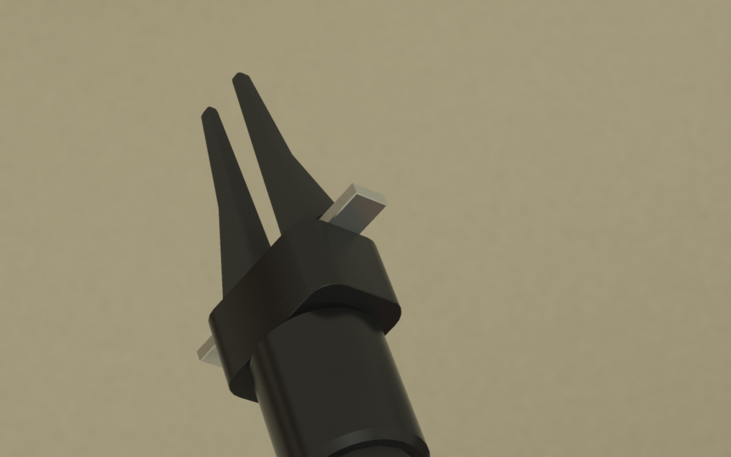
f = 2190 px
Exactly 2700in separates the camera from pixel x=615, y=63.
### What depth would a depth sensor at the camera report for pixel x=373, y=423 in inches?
30.6in.

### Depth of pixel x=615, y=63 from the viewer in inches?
I think there's been a mix-up: it looks like 85.4in, not 2700in.

